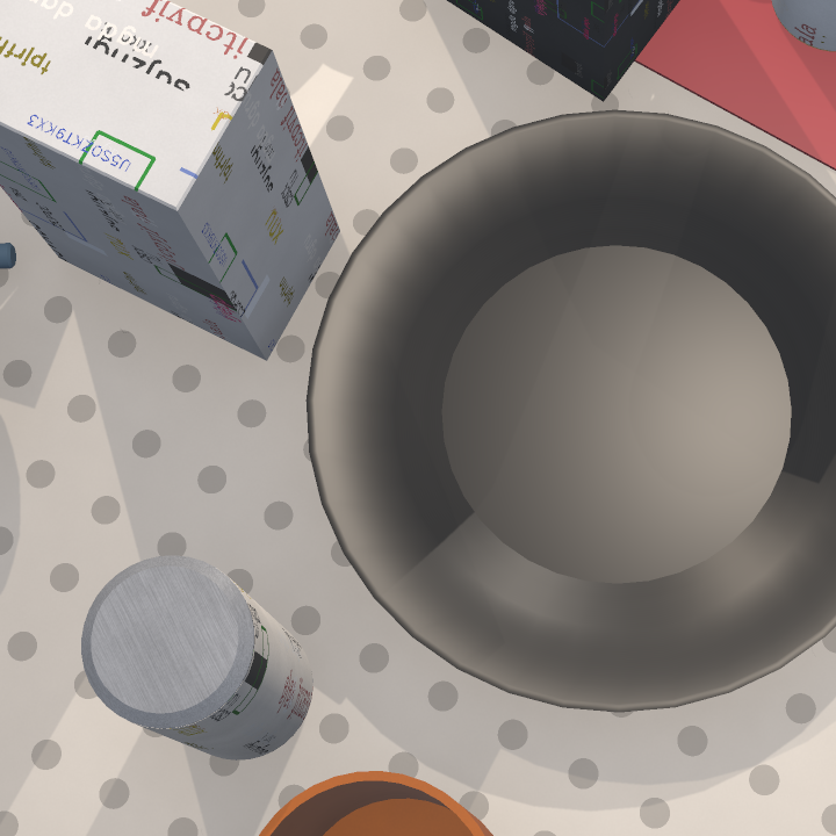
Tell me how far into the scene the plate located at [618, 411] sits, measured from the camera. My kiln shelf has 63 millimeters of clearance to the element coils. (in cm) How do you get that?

Actual size ~ 23.1 cm
Edge pixels: (402, 195), (834, 626)
Size in the image = sqrt((834 - 402)**2 + (626 - 195)**2) = 610 px
Focal length ~ 1910 px
Distance from the camera = focal length * actual size / size in the image = 1910 * 23.1 / 610 = 72.3 cm
